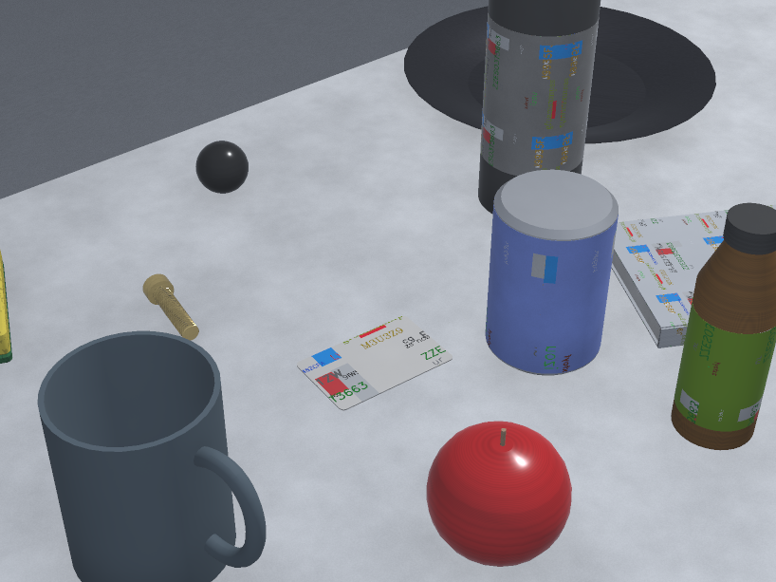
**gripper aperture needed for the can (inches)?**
2.8 inches.

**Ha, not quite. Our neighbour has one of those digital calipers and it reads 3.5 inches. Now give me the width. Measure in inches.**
3.5 inches.

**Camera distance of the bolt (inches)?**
39.8 inches.

